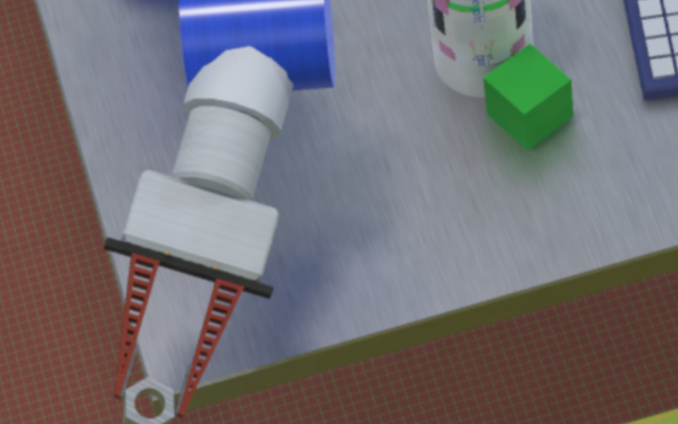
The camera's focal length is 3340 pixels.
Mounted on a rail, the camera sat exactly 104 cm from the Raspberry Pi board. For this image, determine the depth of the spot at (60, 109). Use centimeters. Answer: 345 cm
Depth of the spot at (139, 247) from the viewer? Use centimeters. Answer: 224 cm
